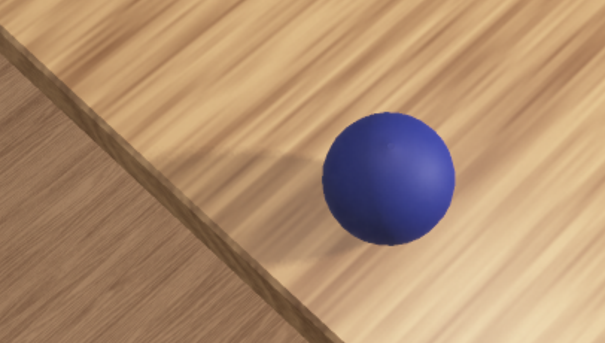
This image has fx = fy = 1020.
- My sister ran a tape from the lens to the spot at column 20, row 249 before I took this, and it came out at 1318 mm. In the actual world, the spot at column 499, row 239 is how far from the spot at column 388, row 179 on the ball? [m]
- 0.057 m
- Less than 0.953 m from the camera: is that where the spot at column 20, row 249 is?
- No
